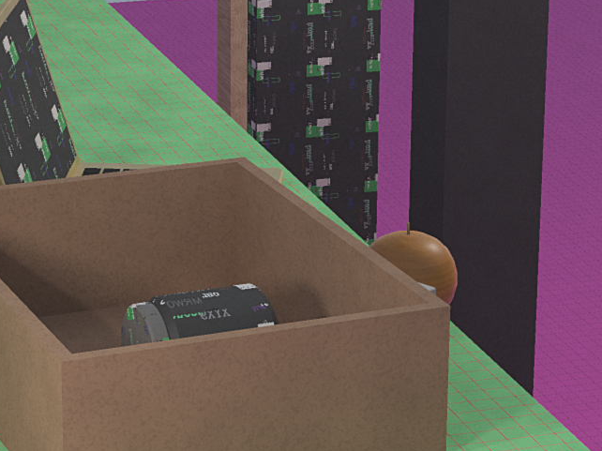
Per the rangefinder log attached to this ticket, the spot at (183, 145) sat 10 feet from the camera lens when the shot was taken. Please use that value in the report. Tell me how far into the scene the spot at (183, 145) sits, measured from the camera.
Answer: 10 feet
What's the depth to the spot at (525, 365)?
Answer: 13 feet
